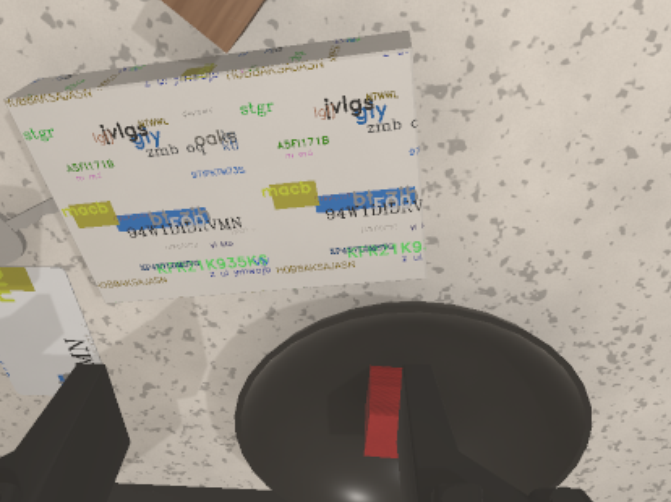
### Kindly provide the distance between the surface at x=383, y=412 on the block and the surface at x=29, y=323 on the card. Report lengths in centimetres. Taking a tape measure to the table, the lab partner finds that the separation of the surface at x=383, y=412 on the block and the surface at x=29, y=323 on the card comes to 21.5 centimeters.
Straight line: 21.5 centimeters.

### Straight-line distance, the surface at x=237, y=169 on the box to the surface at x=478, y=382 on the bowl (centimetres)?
It comes to 19.7 centimeters.

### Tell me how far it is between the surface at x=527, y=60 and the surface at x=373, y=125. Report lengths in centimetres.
Straight line: 7.2 centimeters.

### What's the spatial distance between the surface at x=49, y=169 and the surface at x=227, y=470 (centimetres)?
It comes to 26 centimeters.

